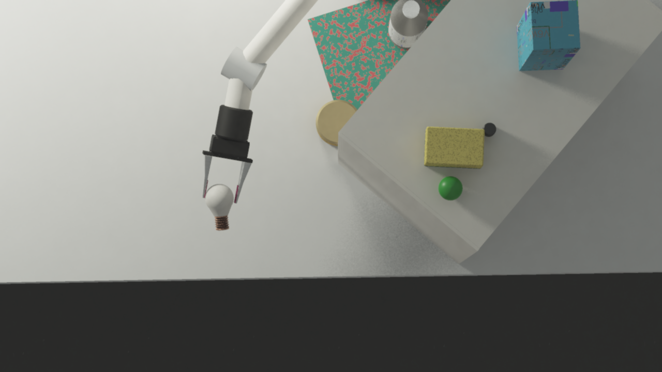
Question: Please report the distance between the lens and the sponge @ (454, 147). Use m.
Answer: 2.8 metres

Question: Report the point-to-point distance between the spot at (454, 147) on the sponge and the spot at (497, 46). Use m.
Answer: 0.2 metres

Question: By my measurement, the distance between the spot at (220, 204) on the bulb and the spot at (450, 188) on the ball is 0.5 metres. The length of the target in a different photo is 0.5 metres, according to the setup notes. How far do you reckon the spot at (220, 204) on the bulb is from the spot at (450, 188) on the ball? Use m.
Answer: 0.5 metres

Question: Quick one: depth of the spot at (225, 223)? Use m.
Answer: 3.1 metres

